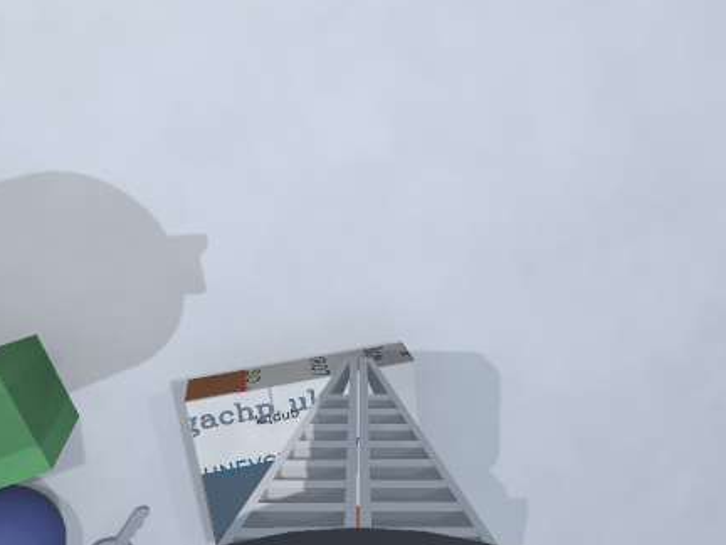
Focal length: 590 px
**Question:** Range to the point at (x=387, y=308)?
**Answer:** 0.307m

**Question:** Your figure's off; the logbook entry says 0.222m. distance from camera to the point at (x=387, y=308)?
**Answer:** 0.222m

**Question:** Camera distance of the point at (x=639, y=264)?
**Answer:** 0.238m

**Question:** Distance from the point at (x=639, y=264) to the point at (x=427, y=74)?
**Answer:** 0.116m

